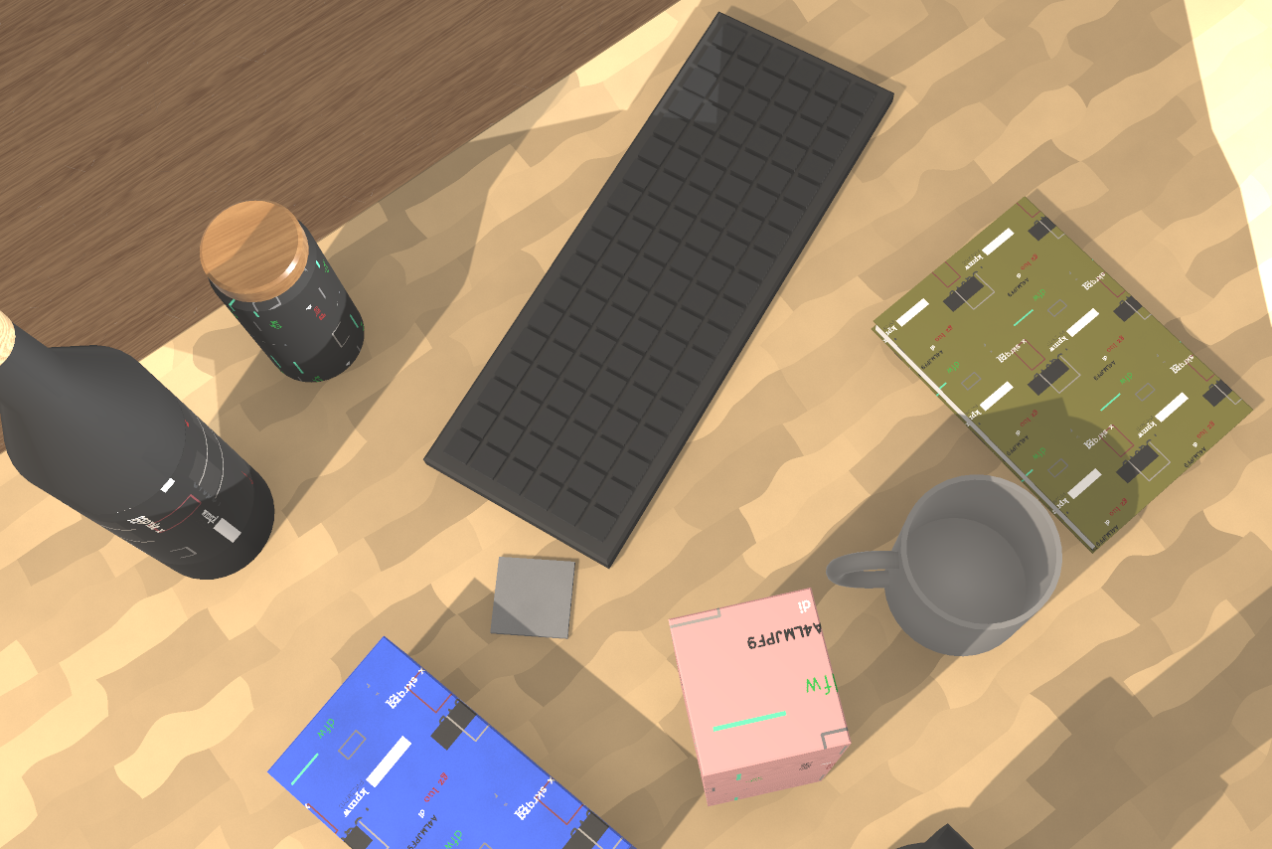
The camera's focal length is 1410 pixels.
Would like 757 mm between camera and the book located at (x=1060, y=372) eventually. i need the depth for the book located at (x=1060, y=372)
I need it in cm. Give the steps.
Actual span ≈ 13.1 cm
Opposite edges: (983, 443), (1132, 297)
Apparent span = √((1132 − 983)² + (443 − 297)²) = 209 px
Depth = focal length × actual span / apparent span = 1410 × 13.1 / 209 = 88.4 cm
